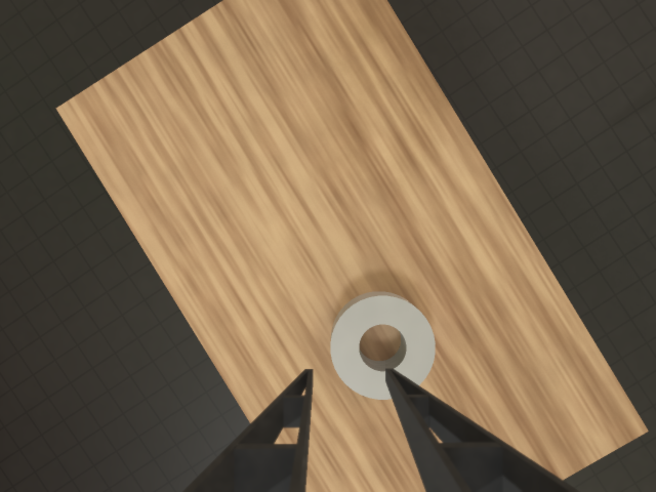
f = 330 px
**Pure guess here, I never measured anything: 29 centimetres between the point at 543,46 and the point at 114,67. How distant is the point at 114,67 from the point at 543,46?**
31 centimetres

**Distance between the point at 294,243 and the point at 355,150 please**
8 centimetres

